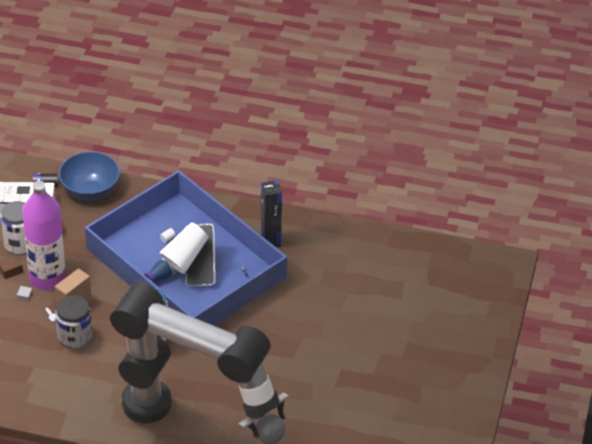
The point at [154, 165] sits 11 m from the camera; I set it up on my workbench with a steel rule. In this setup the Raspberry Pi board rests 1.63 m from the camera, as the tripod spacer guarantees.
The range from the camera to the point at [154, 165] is 11 m.
